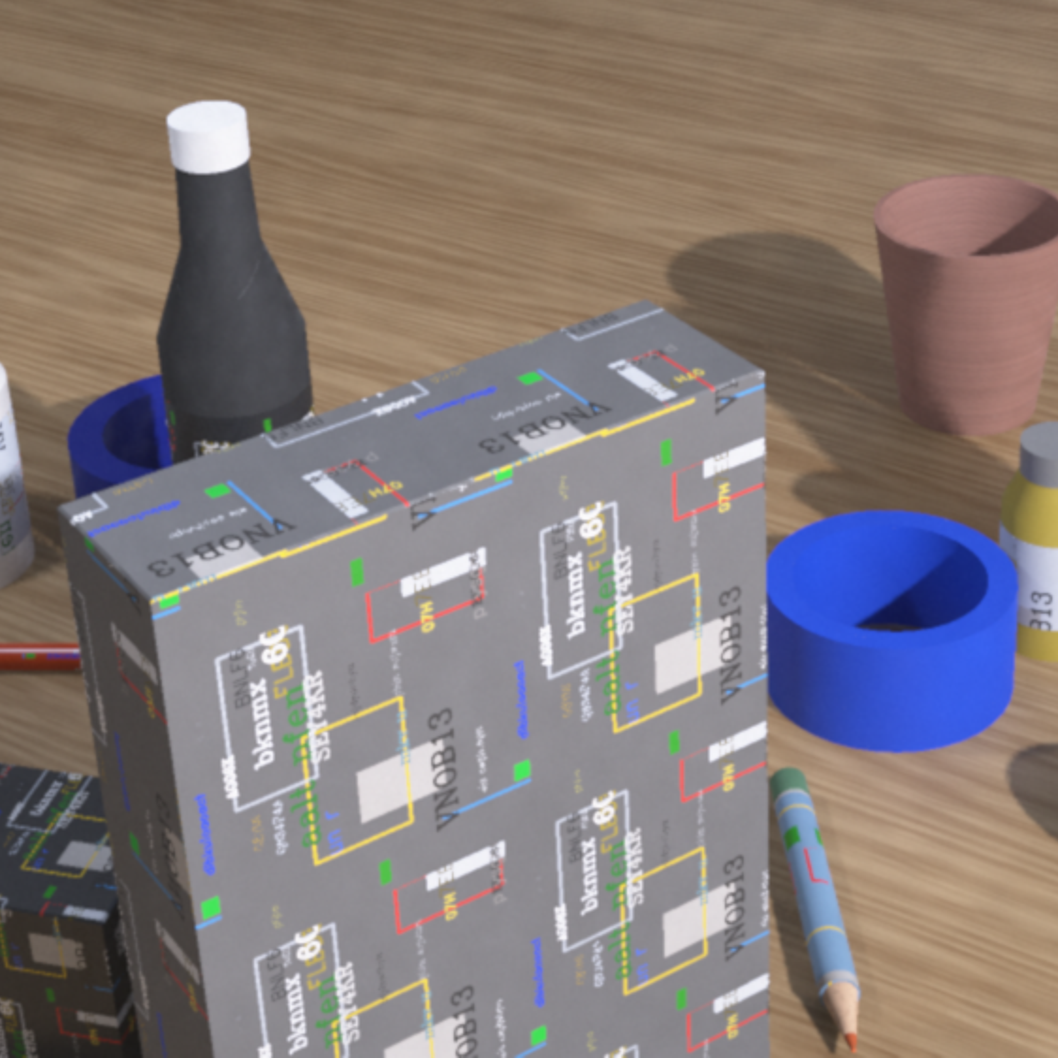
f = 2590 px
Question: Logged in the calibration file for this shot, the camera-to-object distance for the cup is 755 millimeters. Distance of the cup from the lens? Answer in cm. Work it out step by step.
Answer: Depth = 75.5 cm (given)
No estimate is needed, so the answer is 75.5 cm.
